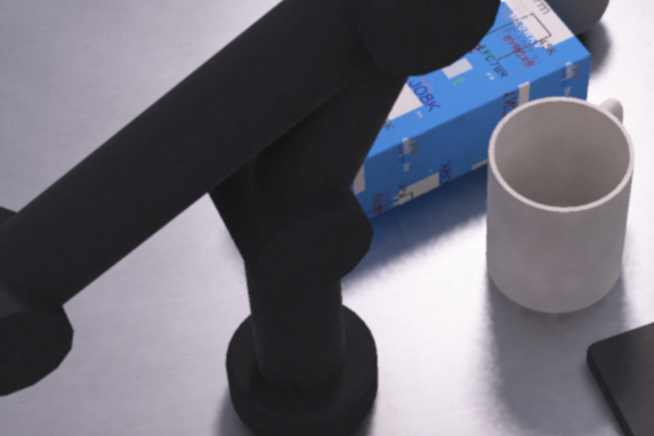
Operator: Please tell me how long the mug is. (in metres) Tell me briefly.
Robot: 0.14 meters.
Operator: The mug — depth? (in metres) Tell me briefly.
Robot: About 1.27 meters.
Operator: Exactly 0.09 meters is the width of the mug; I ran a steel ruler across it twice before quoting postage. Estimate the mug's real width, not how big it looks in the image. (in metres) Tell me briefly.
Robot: 0.09 meters wide.
